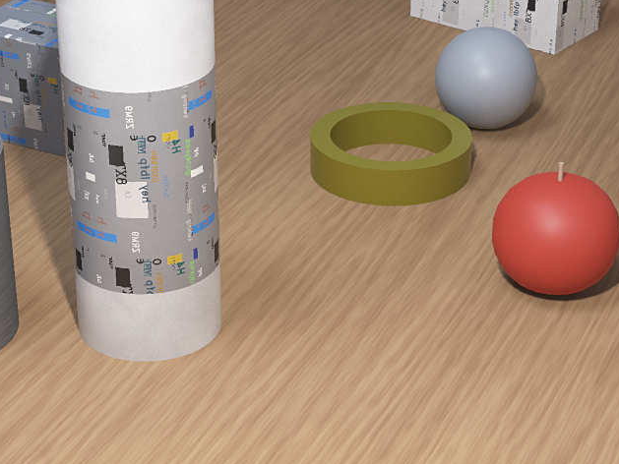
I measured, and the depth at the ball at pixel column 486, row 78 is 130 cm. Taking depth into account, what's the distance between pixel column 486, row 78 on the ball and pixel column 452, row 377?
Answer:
Around 33.8 cm
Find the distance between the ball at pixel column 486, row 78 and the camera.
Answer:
130 cm
